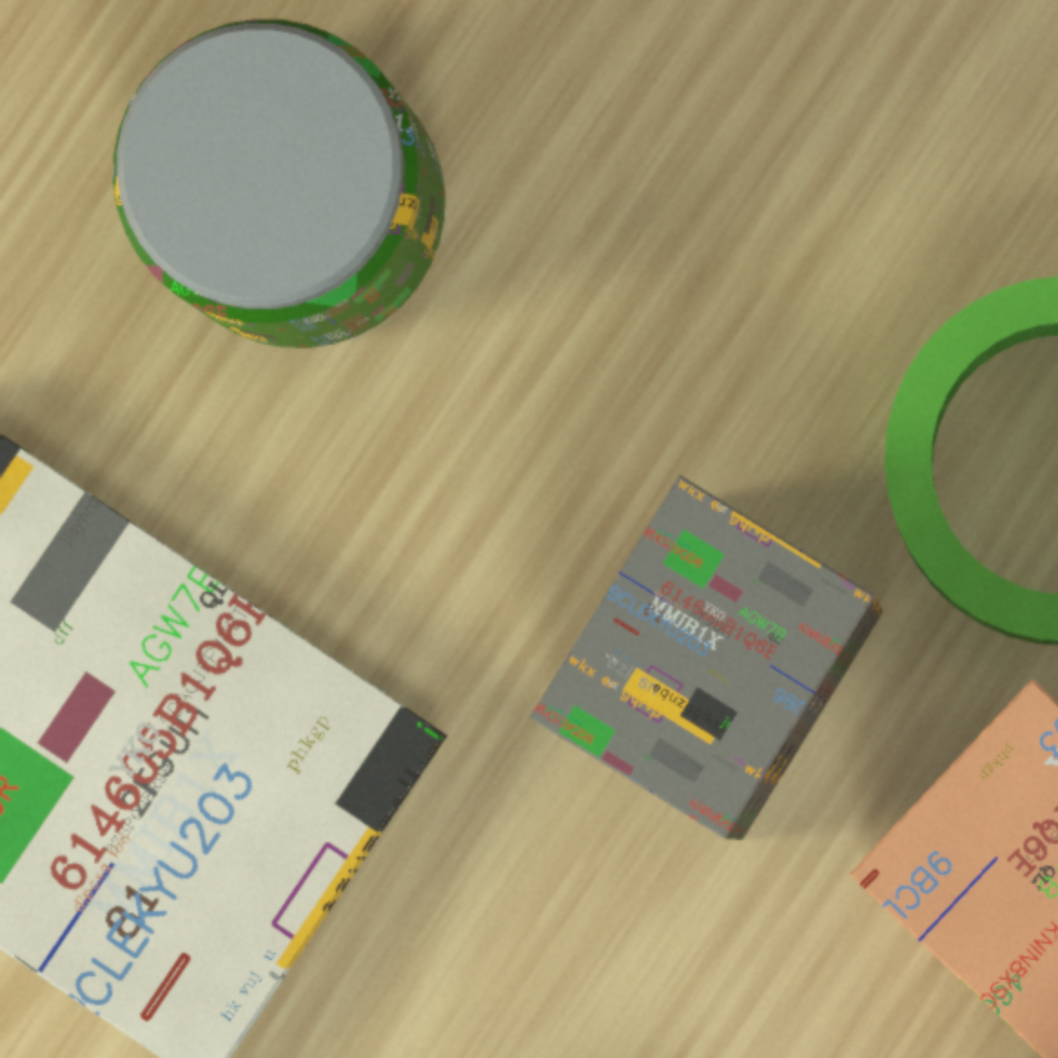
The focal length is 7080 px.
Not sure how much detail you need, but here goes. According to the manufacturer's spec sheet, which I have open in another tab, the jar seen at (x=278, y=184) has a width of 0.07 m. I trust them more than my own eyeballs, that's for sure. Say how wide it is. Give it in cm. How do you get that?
Real span = 7.0 cm (as stated)
So the width is 7.0 cm.
